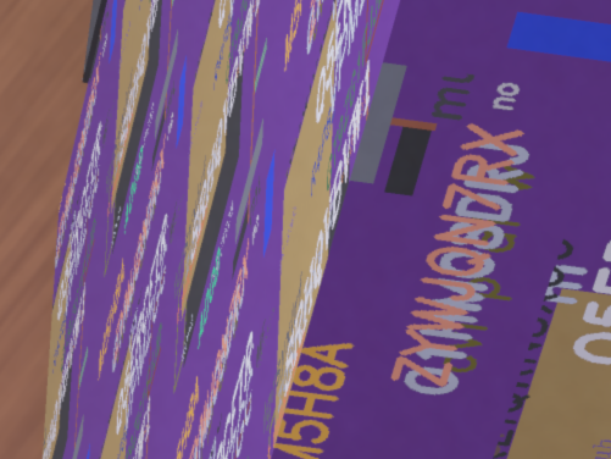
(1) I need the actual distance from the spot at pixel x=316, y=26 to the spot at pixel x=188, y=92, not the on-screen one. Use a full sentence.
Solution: Measured in 3D, the distance from the spot at pixel x=316, y=26 to the spot at pixel x=188, y=92 is 4.6 inches.
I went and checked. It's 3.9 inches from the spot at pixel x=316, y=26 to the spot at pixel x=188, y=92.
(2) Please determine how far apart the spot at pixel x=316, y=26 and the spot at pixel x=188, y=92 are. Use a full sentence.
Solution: The direct distance between the spot at pixel x=316, y=26 and the spot at pixel x=188, y=92 works out to 3.9 inches.
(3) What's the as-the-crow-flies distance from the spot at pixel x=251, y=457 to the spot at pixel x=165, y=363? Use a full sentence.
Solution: The segment joining the spot at pixel x=251, y=457 and the spot at pixel x=165, y=363 has a length of 3.2 inches.
